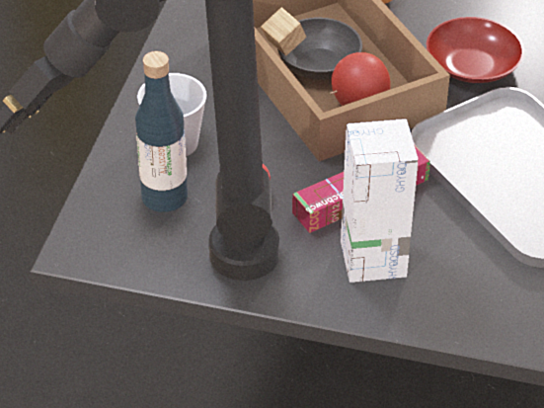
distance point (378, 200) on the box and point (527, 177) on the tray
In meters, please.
~0.31 meters
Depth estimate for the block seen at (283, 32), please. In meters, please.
About 2.09 meters.
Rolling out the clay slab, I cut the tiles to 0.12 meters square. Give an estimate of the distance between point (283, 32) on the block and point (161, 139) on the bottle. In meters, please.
Around 0.31 meters.
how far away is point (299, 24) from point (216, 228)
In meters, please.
Close to 0.36 meters.
